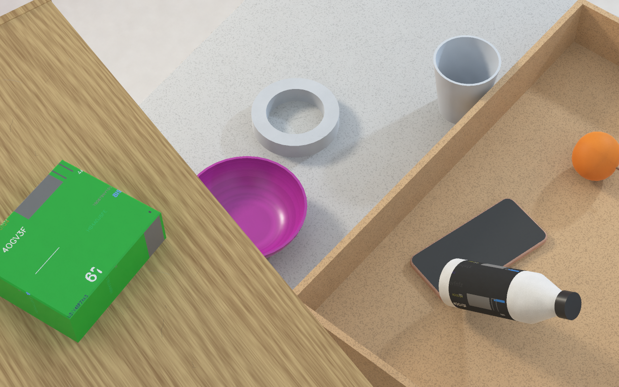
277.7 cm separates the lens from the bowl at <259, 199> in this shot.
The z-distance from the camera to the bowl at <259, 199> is 277.7 cm.
